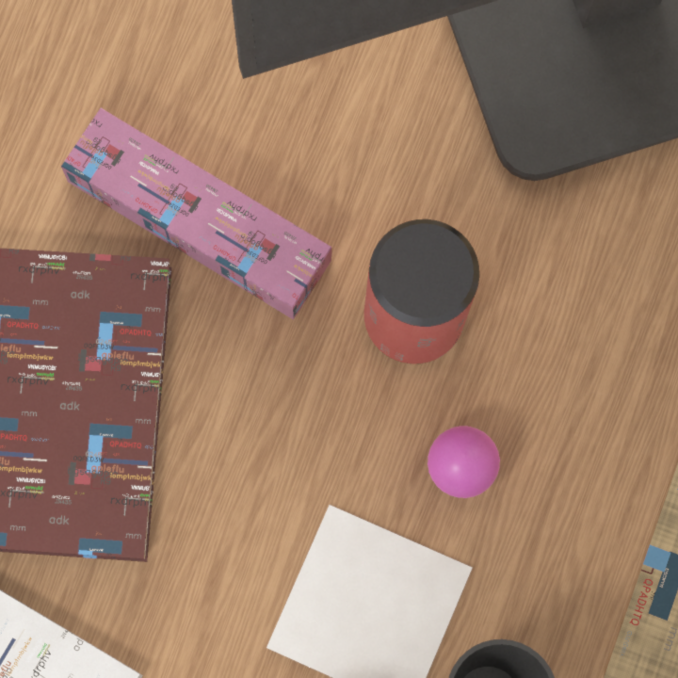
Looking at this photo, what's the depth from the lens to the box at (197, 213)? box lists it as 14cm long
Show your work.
Actual size = 14.0 cm, as given
Edges: (78, 140), (315, 284)
Size in pixels = √((315 - 78)² + (284 - 140)²) = 277 px
Focal length ≈ 1850 px
Depth = focal length · actual size / size in pixels = 1850 · 14.0 / 277 = 93.5 cm
